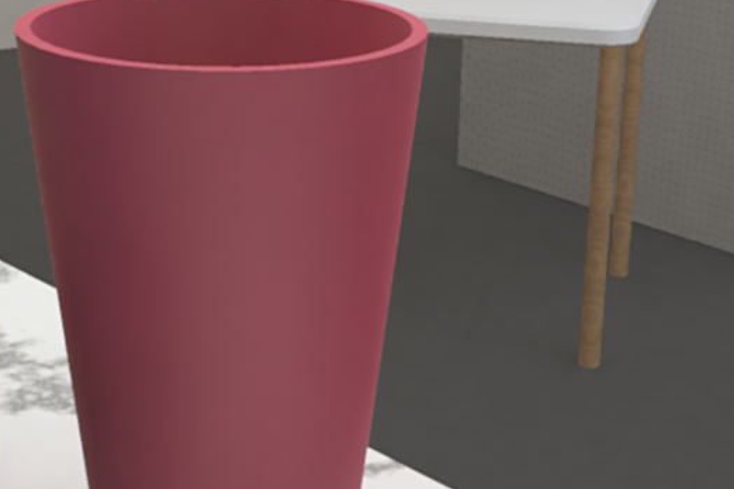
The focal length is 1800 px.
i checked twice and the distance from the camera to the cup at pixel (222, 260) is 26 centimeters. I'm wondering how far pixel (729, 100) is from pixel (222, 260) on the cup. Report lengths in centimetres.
199.4 cm
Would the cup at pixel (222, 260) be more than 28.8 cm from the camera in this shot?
no
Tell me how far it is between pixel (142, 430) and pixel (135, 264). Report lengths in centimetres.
2.8 cm
